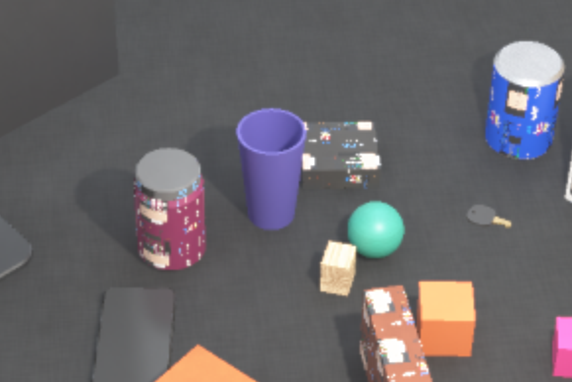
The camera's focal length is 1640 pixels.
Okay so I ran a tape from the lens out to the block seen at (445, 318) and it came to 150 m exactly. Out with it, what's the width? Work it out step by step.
150 m can't be right, so I'll go by the picture.
Distance from the camera: about 154.5 cm
Edges: (417, 318), (474, 318)
Span in the image = 474 - 417 = 57 px
Physical span = distance from the camera * span in the image / focal length = 154.5 * 57 / 1640 = 5.4 cm
